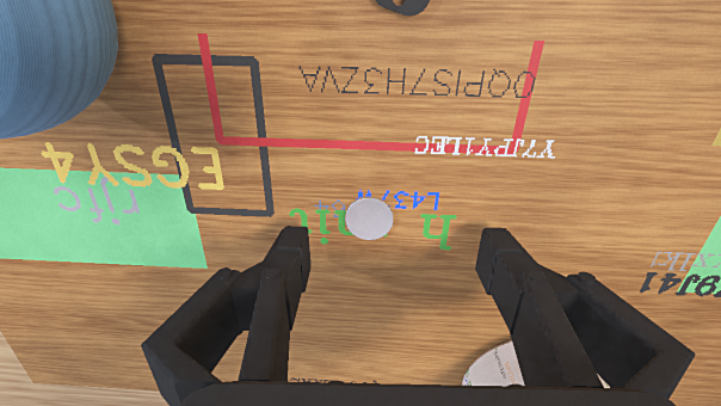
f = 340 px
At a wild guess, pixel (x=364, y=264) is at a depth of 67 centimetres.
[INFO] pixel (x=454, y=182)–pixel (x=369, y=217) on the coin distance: 3.7 centimetres
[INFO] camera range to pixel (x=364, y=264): 15.4 centimetres
